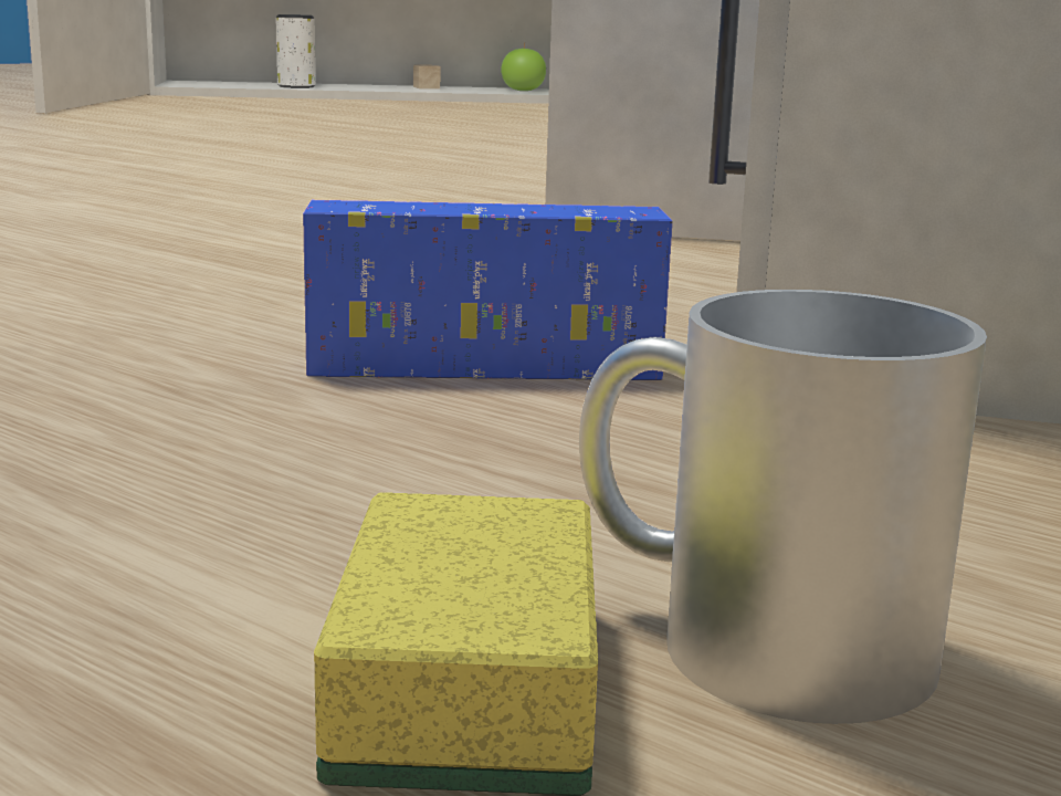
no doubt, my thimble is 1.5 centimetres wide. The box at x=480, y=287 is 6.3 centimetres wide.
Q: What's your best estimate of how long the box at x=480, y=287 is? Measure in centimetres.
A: Roughly 13.1 centimetres.
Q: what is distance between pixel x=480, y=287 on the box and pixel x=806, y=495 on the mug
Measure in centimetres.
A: Roughly 24.2 centimetres.
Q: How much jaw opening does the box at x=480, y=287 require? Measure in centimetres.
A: 6.3 centimetres.
